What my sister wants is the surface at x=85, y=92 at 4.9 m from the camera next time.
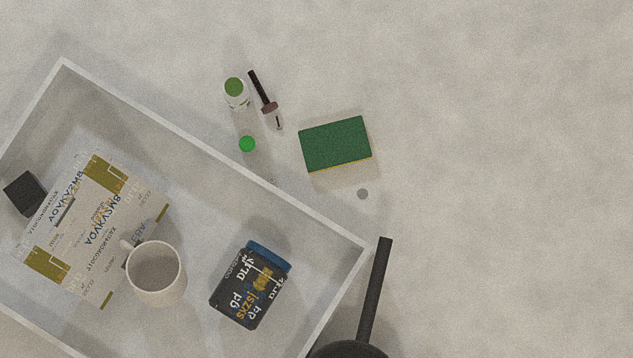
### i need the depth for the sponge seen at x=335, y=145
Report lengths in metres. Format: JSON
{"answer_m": 2.58}

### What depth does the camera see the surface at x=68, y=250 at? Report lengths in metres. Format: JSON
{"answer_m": 2.46}

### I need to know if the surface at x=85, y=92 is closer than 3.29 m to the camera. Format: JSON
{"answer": true}

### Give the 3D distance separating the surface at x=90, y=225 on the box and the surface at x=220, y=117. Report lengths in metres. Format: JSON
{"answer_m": 0.3}

